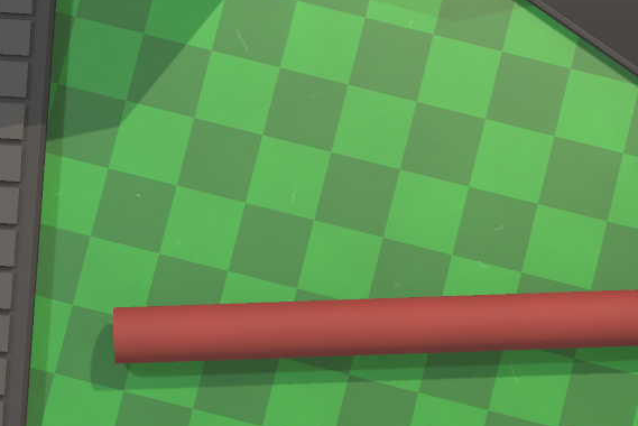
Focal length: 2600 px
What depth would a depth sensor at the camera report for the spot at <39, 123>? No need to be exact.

The spot at <39, 123> sits about 46 in away.

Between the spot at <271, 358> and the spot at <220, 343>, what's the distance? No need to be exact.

My estimate is 1 in.

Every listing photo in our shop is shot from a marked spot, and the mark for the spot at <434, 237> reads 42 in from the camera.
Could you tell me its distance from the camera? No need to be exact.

It's 42 in.

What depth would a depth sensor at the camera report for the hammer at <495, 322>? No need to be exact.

It's 41 in away.

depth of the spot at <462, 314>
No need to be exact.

That's 41 in.

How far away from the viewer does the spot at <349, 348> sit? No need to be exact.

It's 41 in away.

